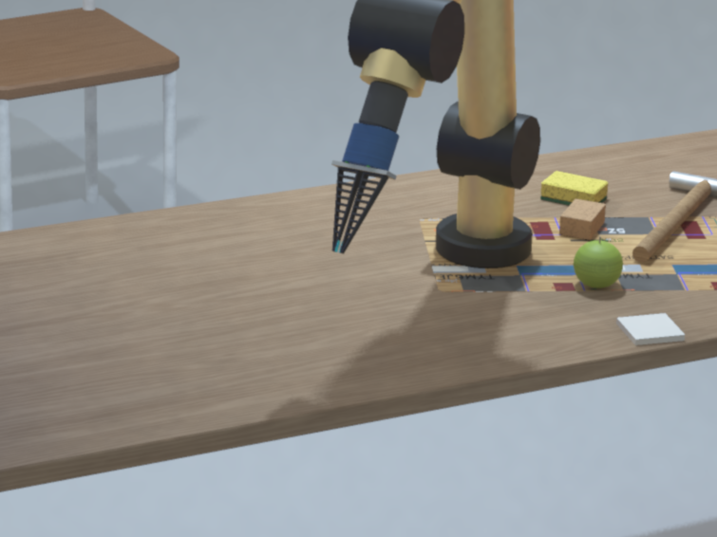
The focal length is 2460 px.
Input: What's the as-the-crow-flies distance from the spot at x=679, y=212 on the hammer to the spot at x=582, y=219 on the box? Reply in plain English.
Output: A straight line from the spot at x=679, y=212 on the hammer to the spot at x=582, y=219 on the box would be 16 centimetres long.
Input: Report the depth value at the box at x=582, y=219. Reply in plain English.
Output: The box at x=582, y=219 has a depth from the camera of 353 centimetres.
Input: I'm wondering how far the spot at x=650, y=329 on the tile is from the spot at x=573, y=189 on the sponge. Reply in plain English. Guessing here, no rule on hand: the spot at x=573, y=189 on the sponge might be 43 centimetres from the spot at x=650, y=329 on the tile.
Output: The segment joining the spot at x=573, y=189 on the sponge and the spot at x=650, y=329 on the tile has a length of 46 centimetres.
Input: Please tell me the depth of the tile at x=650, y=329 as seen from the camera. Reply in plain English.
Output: The distance between the lens and the tile at x=650, y=329 is 324 centimetres.
